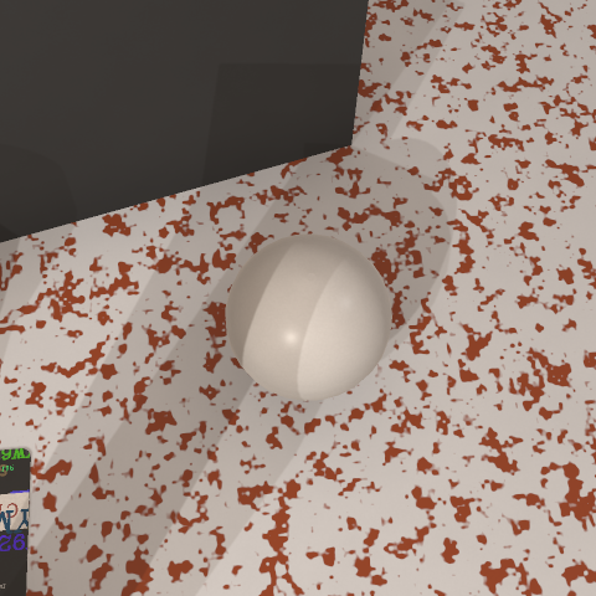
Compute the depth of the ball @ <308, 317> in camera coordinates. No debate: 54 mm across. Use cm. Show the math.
Real size = 5.4 cm (given)
Edge pixels: (250, 259), (367, 375)
Size in pixels = √((367 − 250)² + (375 − 259)²) = 165 px
Focal length ≈ 950 px
Distance from the camera = focal length × real size / size in pixels = 950 × 5.4 / 165 = 31.1 cm
